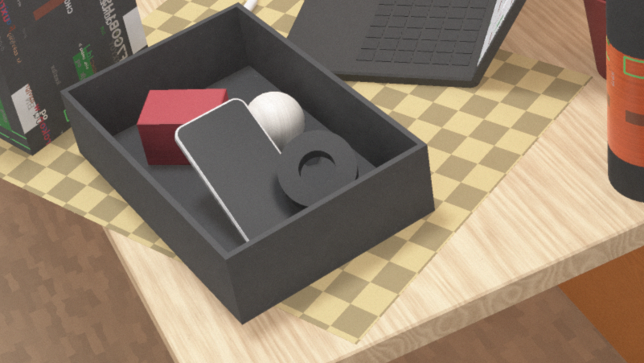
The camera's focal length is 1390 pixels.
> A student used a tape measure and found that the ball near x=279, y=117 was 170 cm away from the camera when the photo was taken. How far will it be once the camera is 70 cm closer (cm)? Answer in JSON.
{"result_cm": 100}
